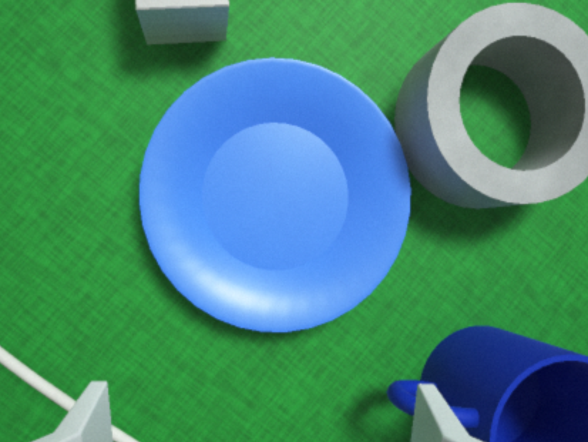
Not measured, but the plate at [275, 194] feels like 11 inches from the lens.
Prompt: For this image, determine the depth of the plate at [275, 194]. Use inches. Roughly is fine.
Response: 12

